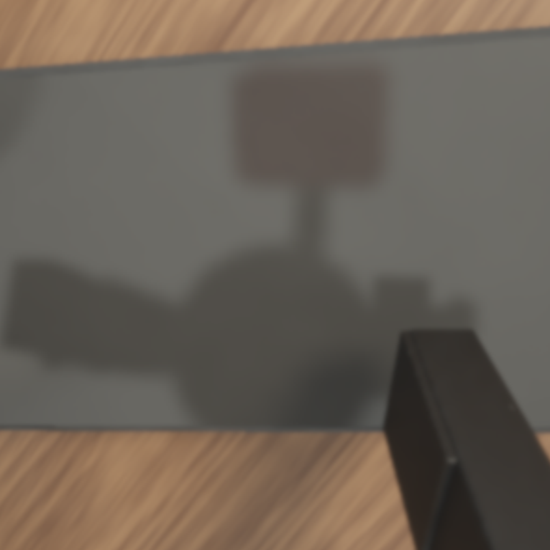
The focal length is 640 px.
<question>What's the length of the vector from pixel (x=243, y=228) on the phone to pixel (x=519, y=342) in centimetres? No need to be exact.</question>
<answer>5</answer>
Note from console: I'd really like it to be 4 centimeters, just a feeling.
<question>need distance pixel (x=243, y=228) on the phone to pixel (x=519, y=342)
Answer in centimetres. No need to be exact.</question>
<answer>5</answer>
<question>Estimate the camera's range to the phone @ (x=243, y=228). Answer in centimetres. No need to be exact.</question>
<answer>11</answer>
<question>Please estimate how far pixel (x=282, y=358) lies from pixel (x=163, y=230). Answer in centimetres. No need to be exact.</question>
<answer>3</answer>
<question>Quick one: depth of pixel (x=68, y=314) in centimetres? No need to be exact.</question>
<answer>12</answer>
